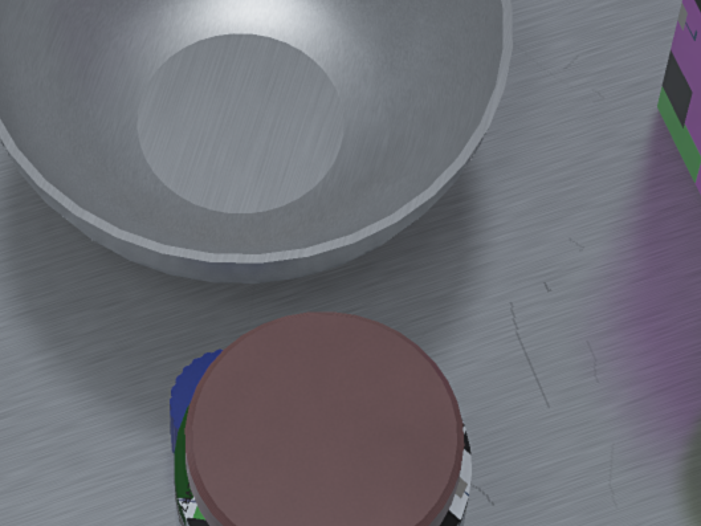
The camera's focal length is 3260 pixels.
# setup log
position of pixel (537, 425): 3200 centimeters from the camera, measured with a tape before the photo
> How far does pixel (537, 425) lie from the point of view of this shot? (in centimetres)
I think there's been a mix-up: it looks like 104.4 centimeters, not 3200 centimeters.
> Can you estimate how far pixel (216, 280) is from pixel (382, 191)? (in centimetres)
approx. 7.9 centimeters
